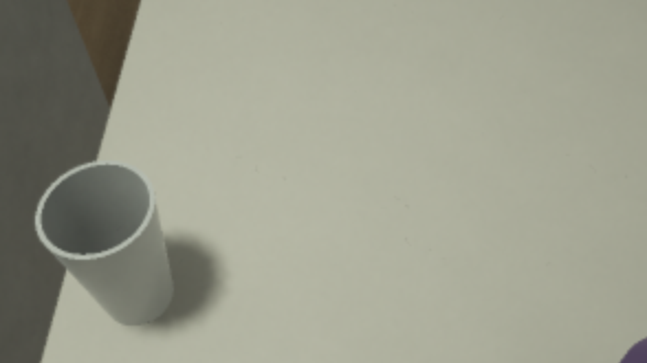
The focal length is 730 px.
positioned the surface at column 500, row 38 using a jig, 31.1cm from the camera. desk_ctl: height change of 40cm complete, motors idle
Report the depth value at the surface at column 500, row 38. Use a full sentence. Relative to the camera, the surface at column 500, row 38 sits at a depth of 31.1cm.
